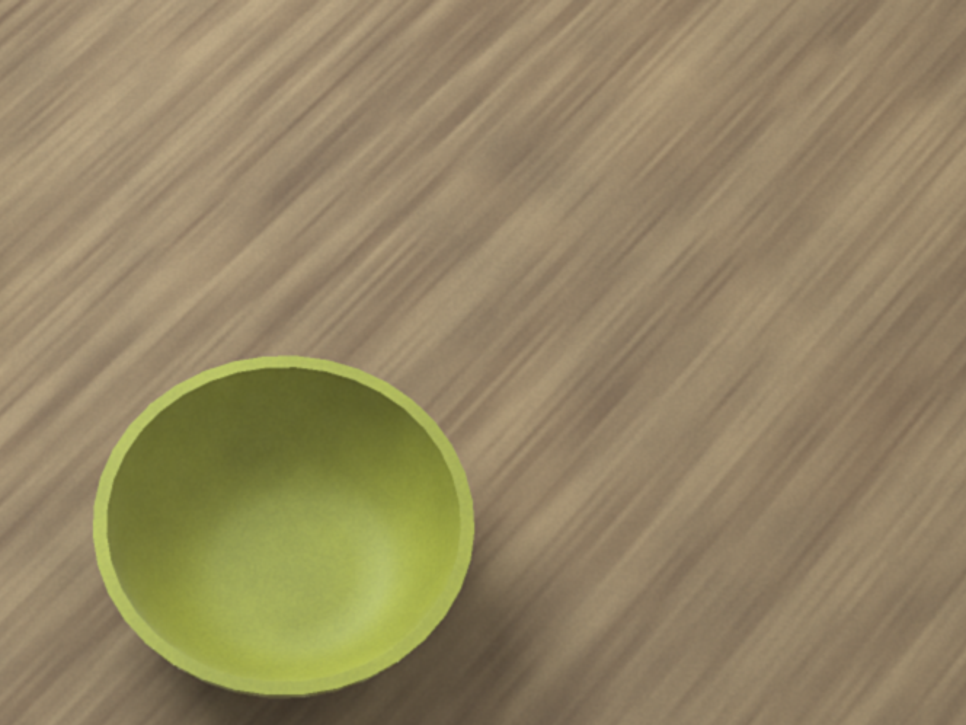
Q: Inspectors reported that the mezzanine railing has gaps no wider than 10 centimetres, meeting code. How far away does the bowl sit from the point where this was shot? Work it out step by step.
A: Actual size ≈ 8.4 cm
Endpoints: (93, 527), (473, 527)
Apparent size = 473 - 93 = 380 px
Focal length ≈ 2140 px
Depth = focal length × actual size / apparent size = 2140 × 8.4 / 380 = 47.3 cm
